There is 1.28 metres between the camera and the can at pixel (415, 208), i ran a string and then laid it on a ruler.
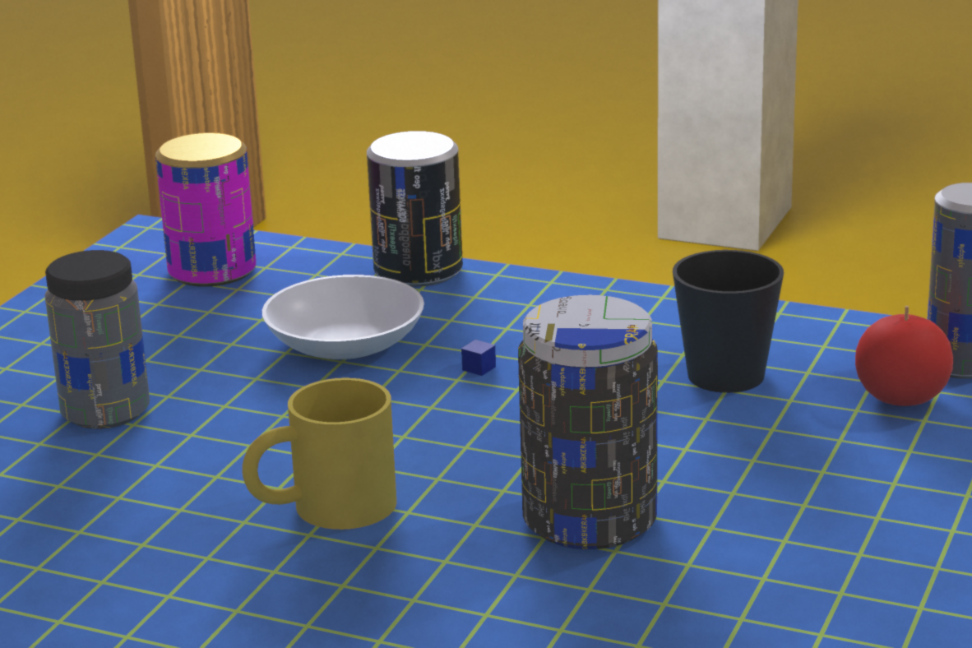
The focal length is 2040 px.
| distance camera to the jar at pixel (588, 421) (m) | 0.97 |
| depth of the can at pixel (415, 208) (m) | 1.28 |
